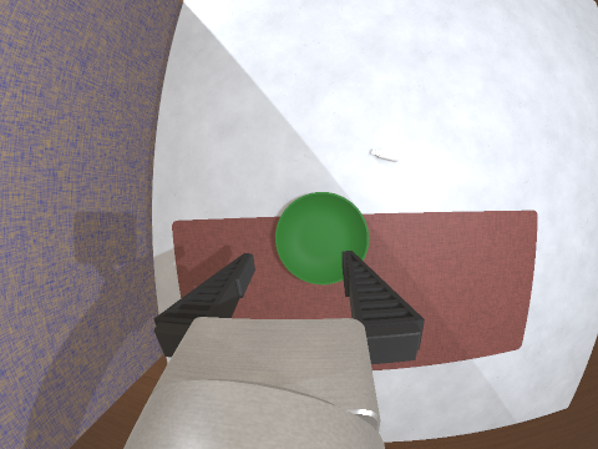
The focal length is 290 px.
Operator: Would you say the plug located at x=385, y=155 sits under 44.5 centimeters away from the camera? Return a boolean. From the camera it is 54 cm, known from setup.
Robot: false
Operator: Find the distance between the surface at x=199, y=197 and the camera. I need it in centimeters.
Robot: The depth is 61.5 centimeters.
